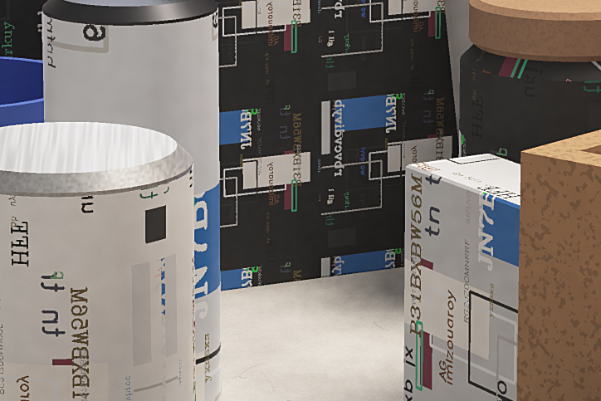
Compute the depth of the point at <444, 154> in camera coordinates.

roughly 1.131 meters

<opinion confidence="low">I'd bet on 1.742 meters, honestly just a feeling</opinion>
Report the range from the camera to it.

roughly 1.131 meters

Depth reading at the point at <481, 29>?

roughly 0.945 meters

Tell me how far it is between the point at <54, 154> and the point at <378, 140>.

roughly 0.354 meters

